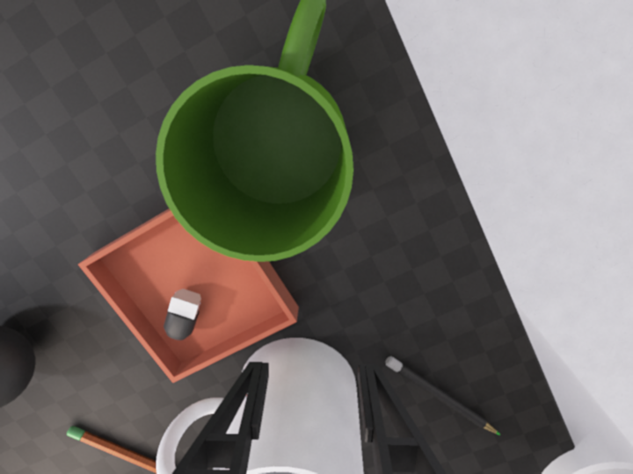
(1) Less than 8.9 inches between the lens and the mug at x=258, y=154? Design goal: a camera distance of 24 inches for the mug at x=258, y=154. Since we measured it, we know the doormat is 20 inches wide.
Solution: no
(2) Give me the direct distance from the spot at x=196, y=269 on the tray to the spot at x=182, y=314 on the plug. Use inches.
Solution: It's about 1.2 inches.
